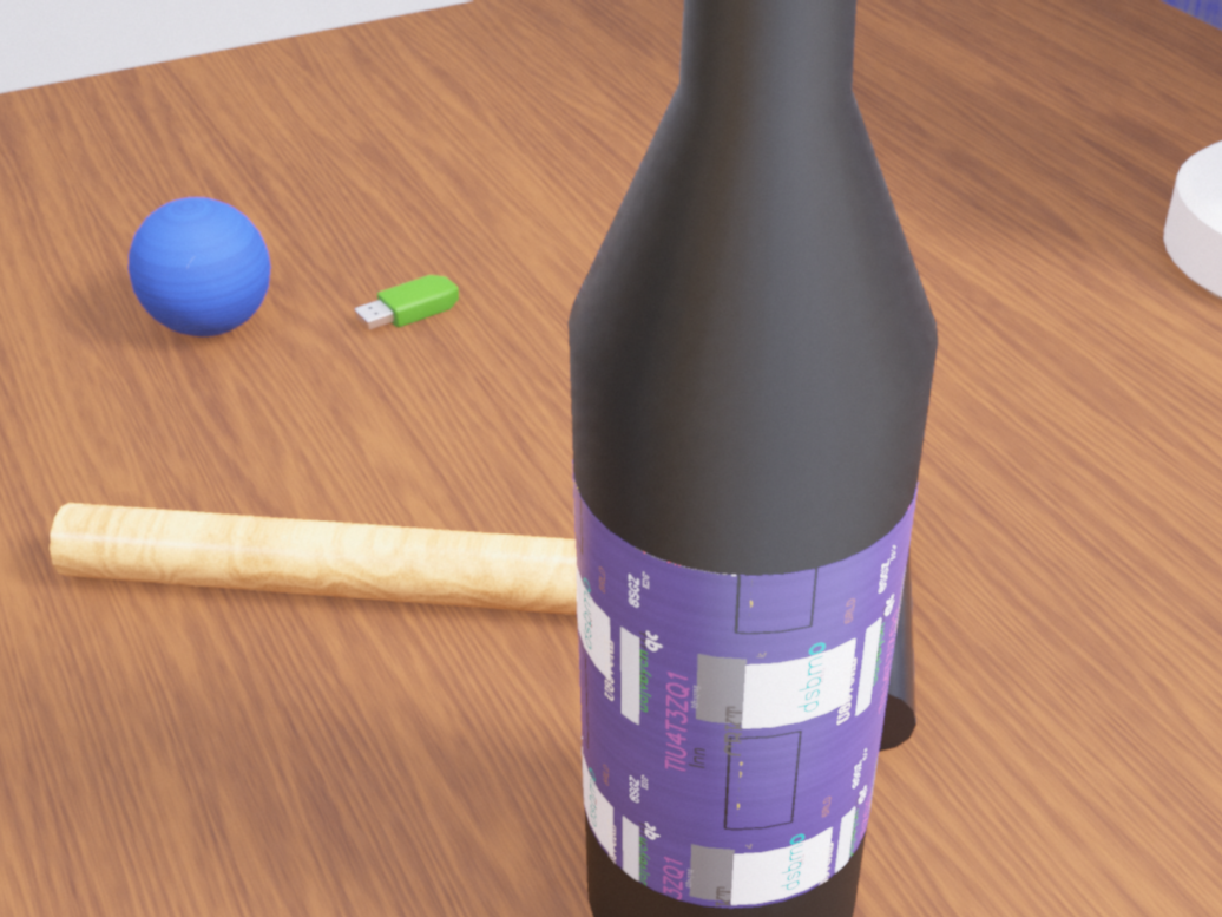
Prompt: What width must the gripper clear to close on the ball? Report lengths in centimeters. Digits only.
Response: 5.5

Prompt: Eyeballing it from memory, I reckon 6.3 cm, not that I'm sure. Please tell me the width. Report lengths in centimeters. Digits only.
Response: 5.5

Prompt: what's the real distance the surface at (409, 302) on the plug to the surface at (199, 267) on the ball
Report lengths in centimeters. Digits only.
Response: 8.8

